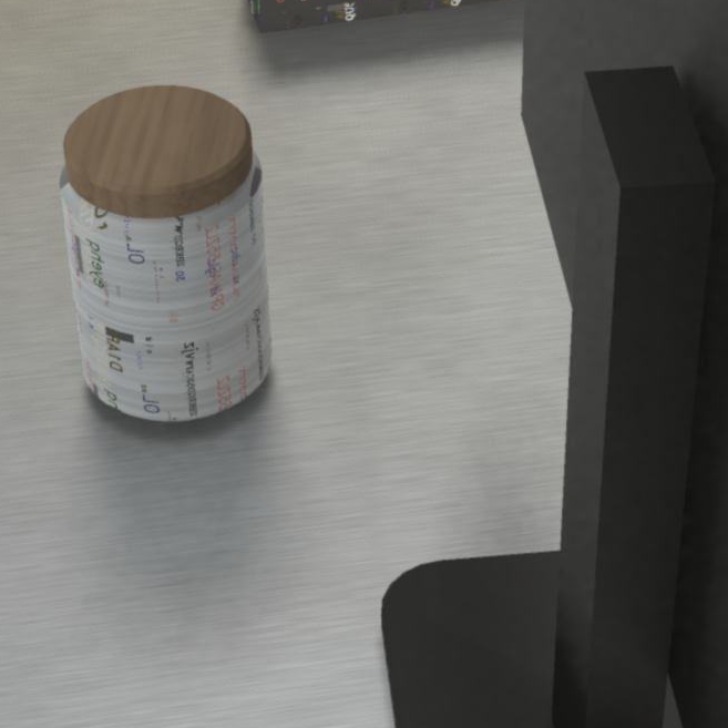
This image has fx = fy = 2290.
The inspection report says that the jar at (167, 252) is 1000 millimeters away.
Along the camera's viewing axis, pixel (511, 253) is 1166 millimeters out.
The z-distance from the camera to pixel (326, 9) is 1327 millimeters.
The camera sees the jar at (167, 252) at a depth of 1000 millimeters.
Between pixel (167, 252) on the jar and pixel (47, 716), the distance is 206 millimeters.
